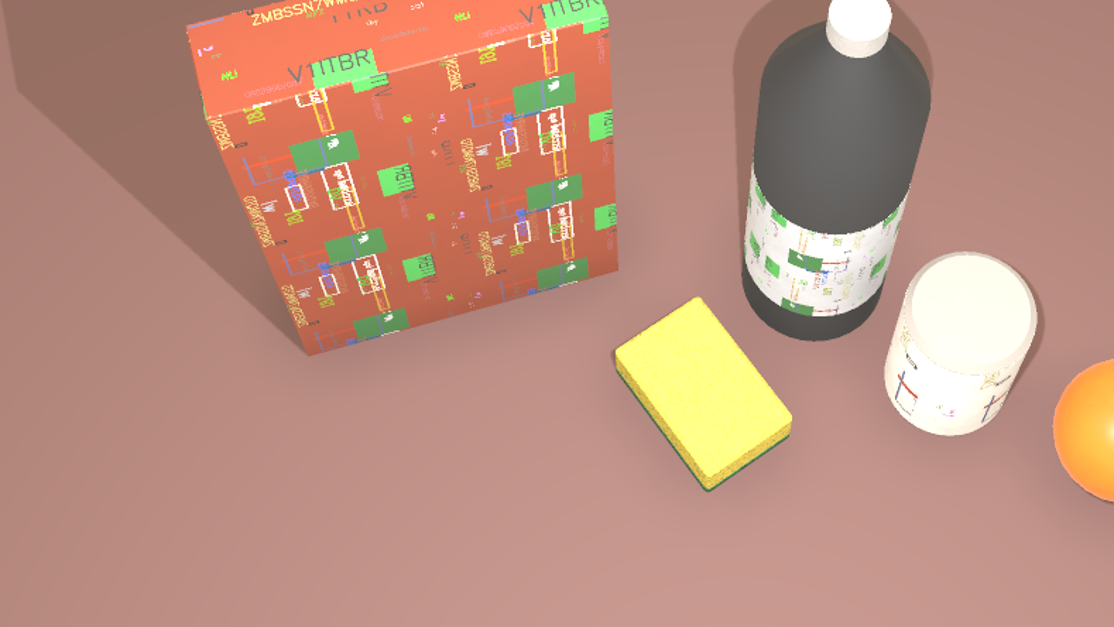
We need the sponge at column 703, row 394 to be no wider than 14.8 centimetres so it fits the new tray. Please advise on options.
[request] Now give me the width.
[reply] 6.6 centimetres
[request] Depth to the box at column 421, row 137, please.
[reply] 97.6 centimetres
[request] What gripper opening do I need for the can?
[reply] 7.1 centimetres
